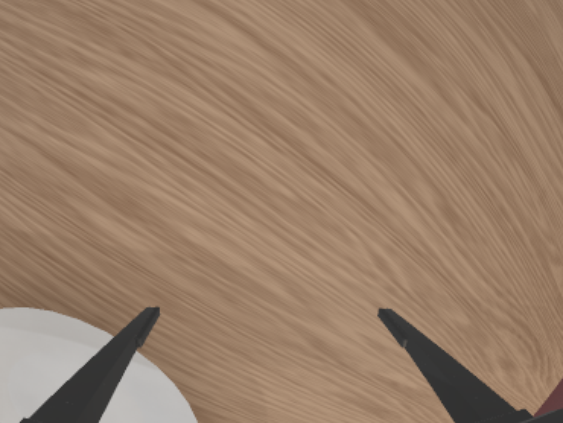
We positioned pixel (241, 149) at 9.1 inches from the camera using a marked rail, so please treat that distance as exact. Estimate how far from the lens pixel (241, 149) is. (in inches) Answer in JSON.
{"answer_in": 9.1}
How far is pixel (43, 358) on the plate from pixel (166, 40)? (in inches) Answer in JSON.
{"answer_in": 11.2}
